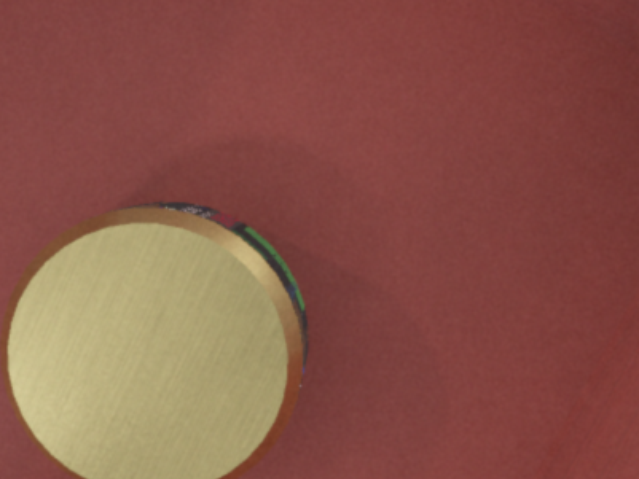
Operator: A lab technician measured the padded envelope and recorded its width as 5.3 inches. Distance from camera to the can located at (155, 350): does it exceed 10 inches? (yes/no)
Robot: No.
